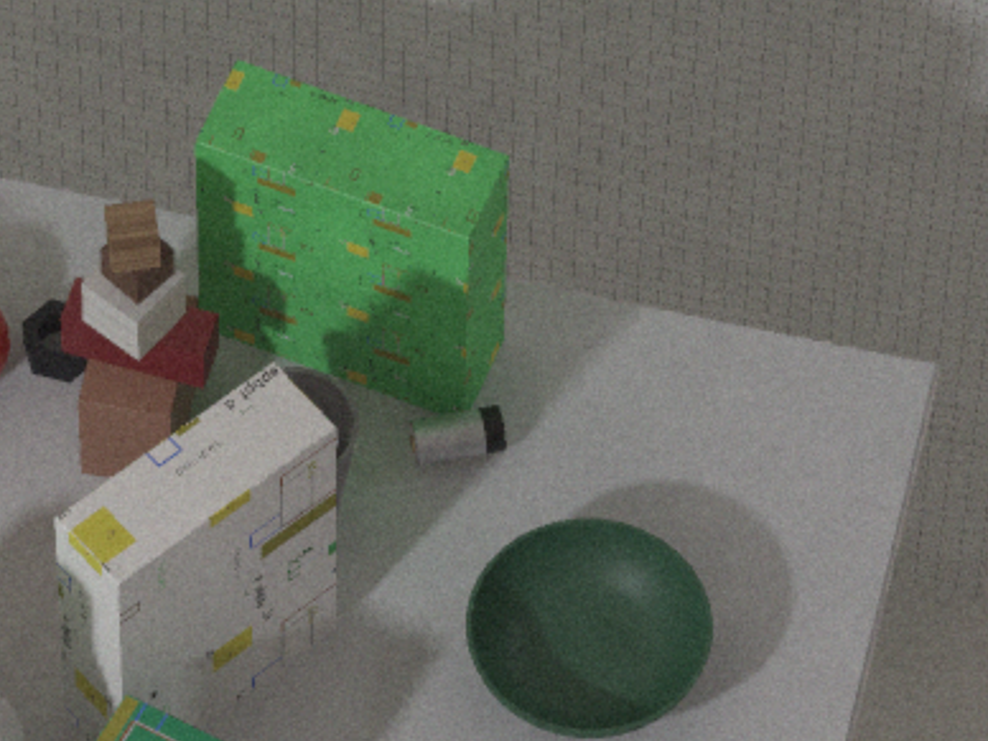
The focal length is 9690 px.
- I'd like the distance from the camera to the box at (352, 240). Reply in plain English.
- The box at (352, 240) has a depth from the camera of 5.27 m.
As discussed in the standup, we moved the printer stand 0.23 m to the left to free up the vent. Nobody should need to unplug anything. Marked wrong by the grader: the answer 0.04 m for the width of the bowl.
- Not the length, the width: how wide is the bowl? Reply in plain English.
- In reality, the bowl is 0.13 m wide.
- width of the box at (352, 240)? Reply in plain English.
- Edge to edge, the box at (352, 240) spans 0.18 m.
